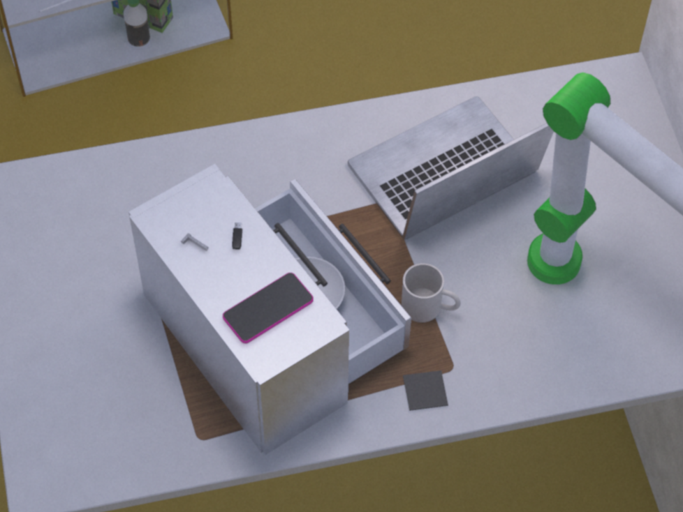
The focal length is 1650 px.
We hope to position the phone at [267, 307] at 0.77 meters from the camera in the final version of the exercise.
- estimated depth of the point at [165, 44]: 4.58 meters
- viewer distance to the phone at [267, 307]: 2.74 meters
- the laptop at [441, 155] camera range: 3.23 meters
